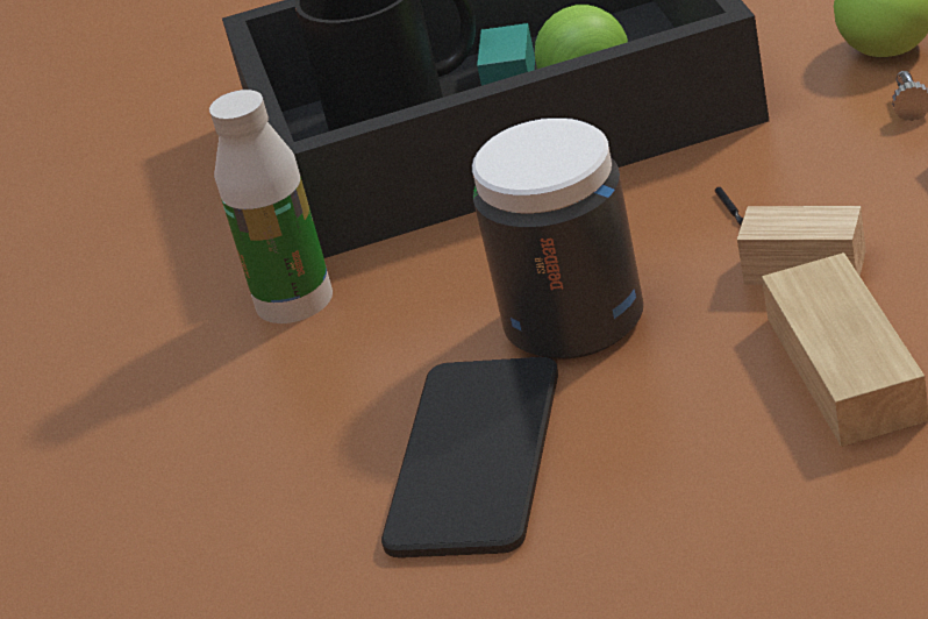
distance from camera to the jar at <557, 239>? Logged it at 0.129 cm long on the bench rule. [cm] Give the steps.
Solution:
0.129 cm can't be right, so I'll go by the picture.
Physical span ≈ 12.9 cm
Endpoints: (534, 122), (578, 356)
Apparent span = √((578 − 534)² + (356 − 122)²) = 238 px
Focal length ≈ 2240 px
Distance from the camera = focal length × physical span ÷ apparent span = 2240 × 12.9 ÷ 238 = 121.4 cm
